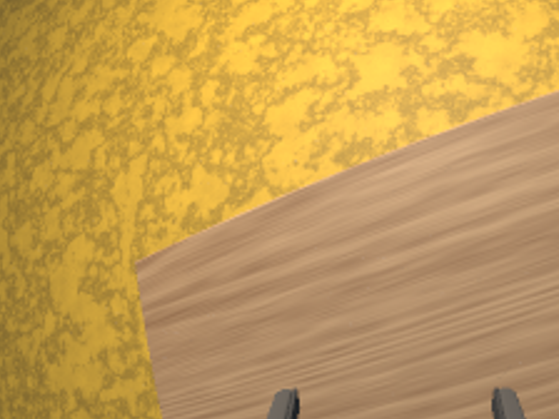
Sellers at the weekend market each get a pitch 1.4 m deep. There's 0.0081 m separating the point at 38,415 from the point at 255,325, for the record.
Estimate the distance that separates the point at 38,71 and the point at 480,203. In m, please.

1.934 m.

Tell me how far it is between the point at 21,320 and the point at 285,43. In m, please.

1.127 m.

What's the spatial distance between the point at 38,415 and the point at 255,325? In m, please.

I think there's been a mix-up: it looks like 1.404 m, not 0.0081 m.

